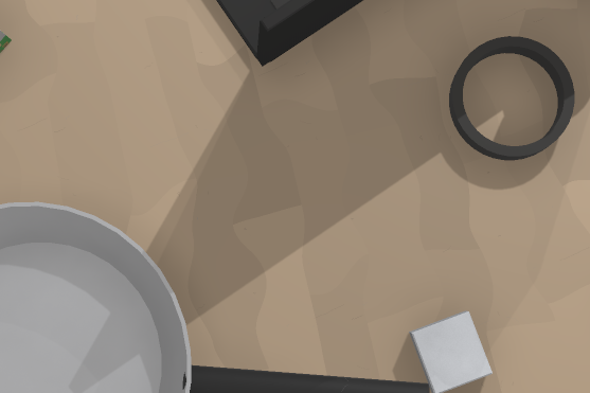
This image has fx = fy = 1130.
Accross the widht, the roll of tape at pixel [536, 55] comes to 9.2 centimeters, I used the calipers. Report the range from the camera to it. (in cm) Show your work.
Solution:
Real size = 9.2 cm (given)
Edge pixels: (449, 97), (573, 97)
Apparent size = 573 - 449 = 124 px
Depth = focal length · real size / apparent size = 1130 · 9.2 / 124 = 83.8 cm
